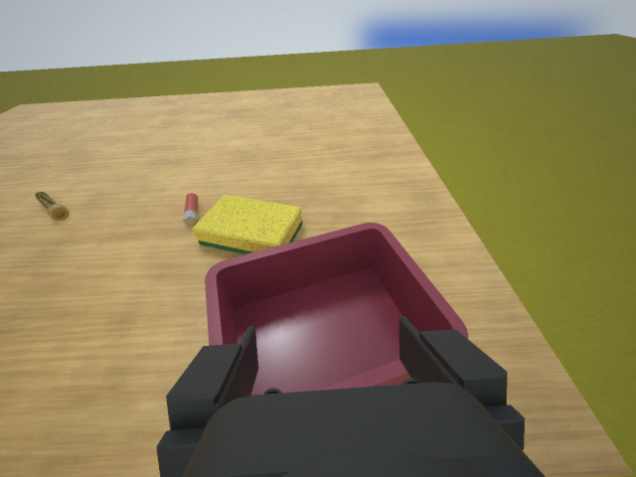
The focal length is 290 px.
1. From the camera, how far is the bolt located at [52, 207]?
346 millimetres
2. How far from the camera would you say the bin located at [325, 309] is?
243 millimetres
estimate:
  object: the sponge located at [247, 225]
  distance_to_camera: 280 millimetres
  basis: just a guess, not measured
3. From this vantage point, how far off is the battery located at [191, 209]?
338 millimetres
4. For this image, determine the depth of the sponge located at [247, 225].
295 millimetres
